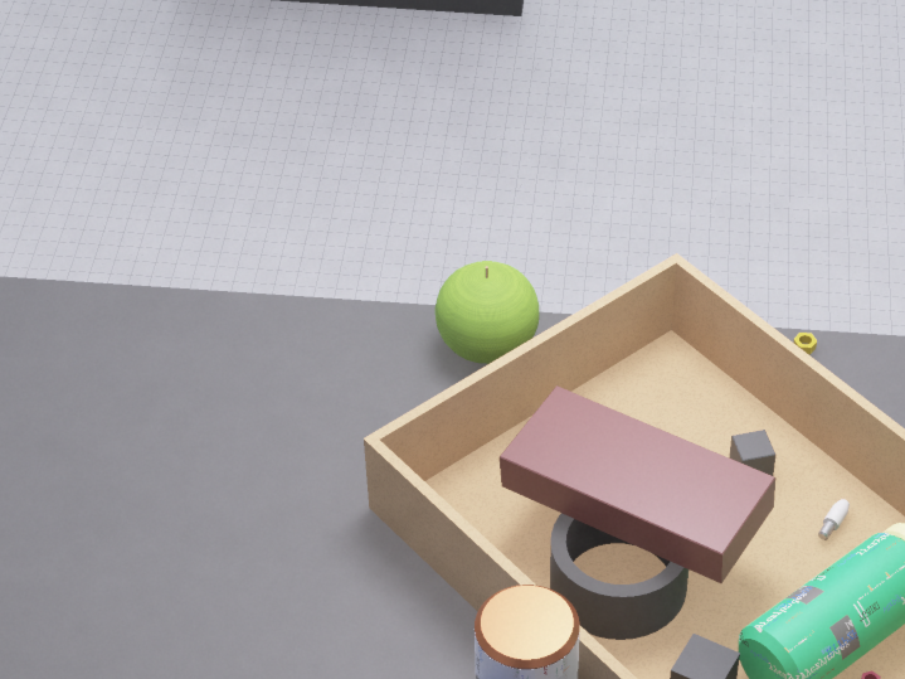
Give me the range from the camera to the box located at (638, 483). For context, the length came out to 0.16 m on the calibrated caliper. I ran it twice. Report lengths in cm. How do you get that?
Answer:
True size: about 16.0 cm (given)
Edge pixels: (522, 430), (755, 534)
Apparent size = sqrt((755 - 522)^2 + (534 - 430)^2) = 255 px
Focal length: about 2110 px
Distance from the camera = focal length * true size / apparent size = 2110 * 16.0 / 255 = 132.4 cm
